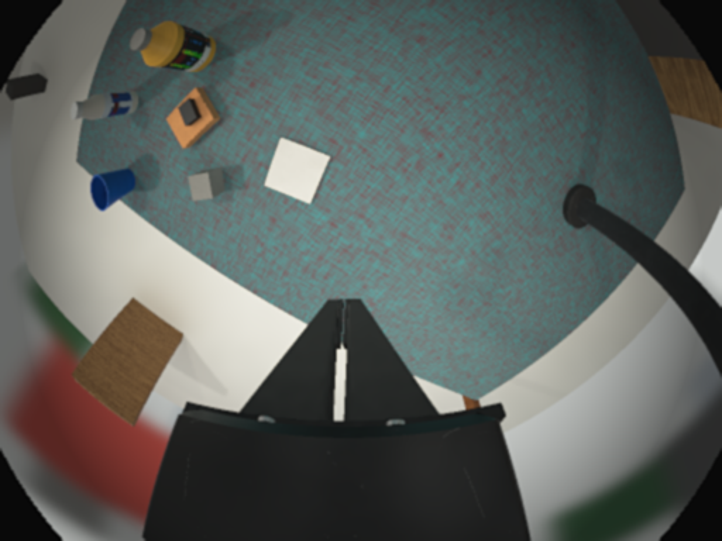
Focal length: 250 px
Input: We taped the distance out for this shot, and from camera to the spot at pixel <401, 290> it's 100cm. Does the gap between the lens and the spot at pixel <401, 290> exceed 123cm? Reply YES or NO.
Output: NO
